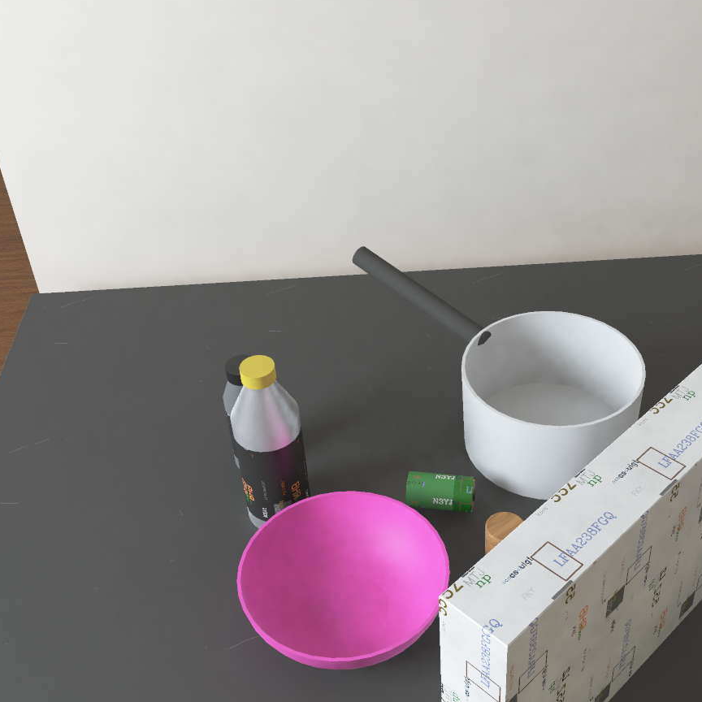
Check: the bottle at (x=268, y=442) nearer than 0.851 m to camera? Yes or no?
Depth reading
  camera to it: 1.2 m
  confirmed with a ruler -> no
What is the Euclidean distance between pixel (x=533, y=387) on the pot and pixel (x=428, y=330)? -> I get 0.201 m.
